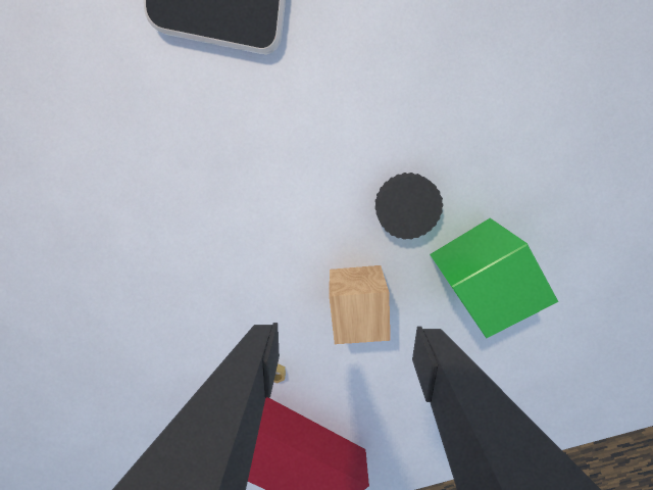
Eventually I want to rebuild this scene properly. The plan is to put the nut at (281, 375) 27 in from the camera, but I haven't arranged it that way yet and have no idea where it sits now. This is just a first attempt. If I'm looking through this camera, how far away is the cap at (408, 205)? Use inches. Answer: around 7.6 in
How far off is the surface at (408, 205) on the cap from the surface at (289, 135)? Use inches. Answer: around 3.2 in
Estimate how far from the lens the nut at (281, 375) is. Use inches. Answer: around 10.2 in
